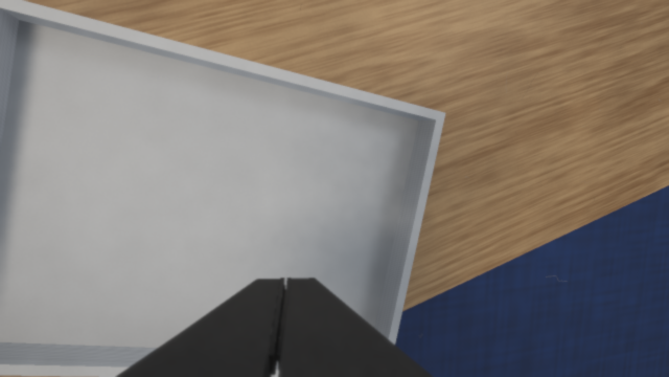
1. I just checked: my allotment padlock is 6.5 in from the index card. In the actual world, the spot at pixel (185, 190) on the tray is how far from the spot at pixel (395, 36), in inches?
About 5.6 in.
